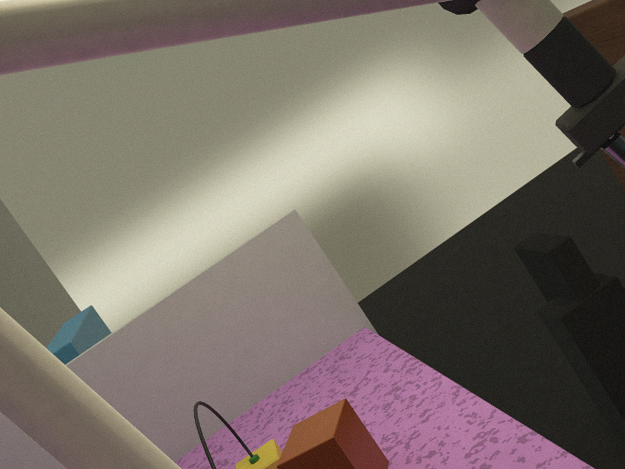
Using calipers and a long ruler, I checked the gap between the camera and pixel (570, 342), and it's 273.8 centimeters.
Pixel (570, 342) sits 273.8 centimeters from the camera.
